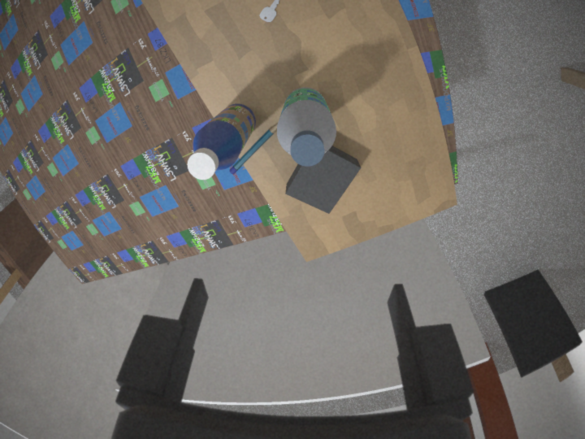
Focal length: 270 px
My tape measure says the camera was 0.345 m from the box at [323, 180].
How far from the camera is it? Using the given value, 0.345 m.
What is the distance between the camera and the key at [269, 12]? The camera is 0.251 m from the key at [269, 12].
